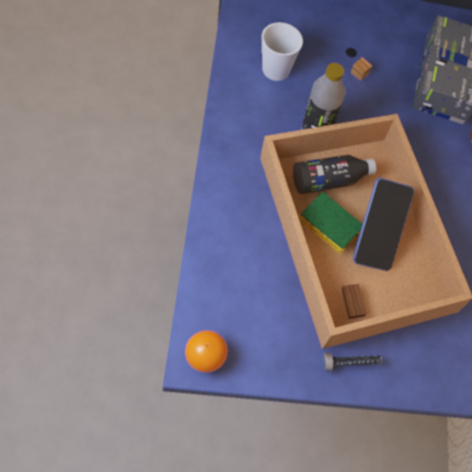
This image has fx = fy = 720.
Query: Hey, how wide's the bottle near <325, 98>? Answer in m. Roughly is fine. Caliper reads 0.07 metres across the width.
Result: 0.07 metres
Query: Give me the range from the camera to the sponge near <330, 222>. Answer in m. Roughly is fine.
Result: 1.63 metres
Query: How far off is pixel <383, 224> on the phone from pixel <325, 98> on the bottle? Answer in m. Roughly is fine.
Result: 0.31 metres
